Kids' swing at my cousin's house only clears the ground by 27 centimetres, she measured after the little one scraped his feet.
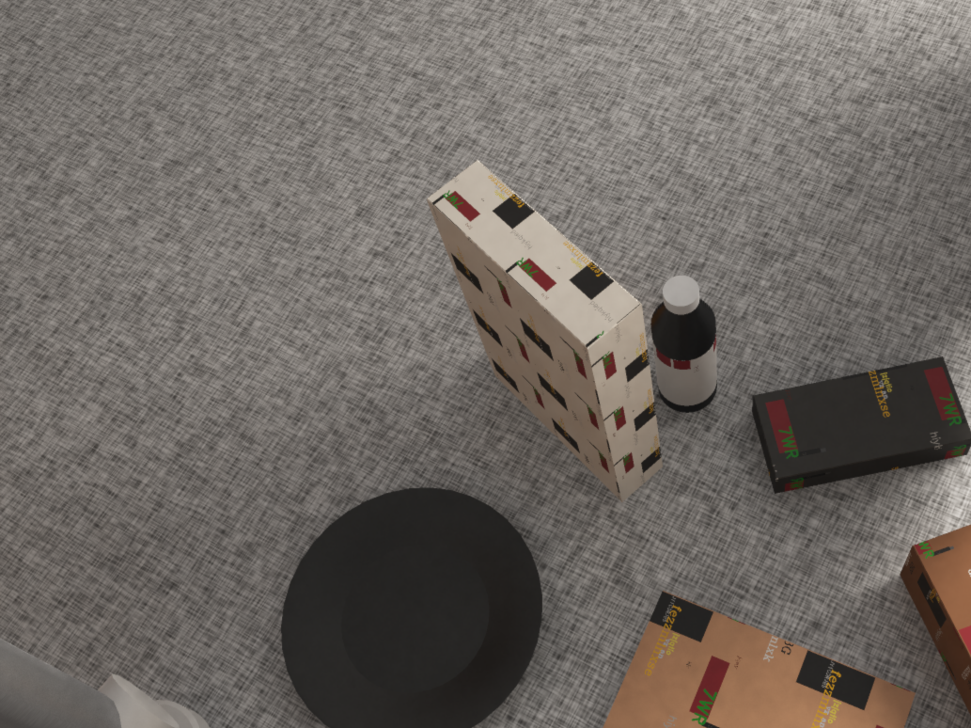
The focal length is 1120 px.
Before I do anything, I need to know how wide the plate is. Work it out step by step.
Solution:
Depth ~ 98.0 cm
Opposite edges: (315, 715), (508, 522)
Span in the image = sqrt((508 - 315)**2 + (715 - 522)**2) = 273 px
Real span = depth * span in the image / focal length = 98.0 * 273 / 1120 = 23.9 cm
